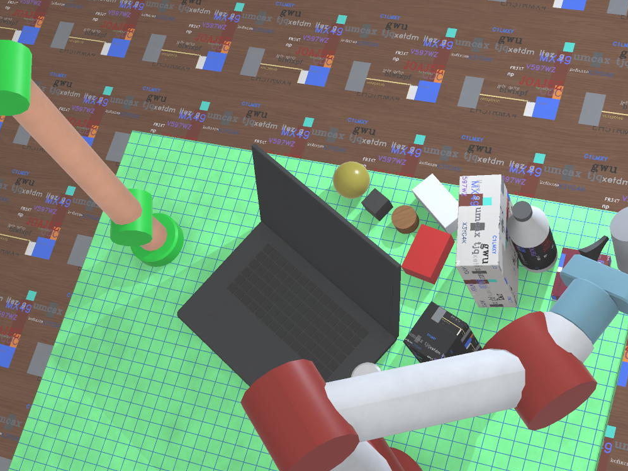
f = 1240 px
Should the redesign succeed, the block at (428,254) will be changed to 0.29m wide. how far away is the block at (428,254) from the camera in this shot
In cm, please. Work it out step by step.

Actual size ≈ 6.5 cm
Endpoints: (410, 245), (445, 261)
Size in the image = √((445 − 410)² + (261 − 245)²) = 38 px
Distance = focal length × actual size / size in the image = 1240 × 6.5 / 38 = 212.1 cm
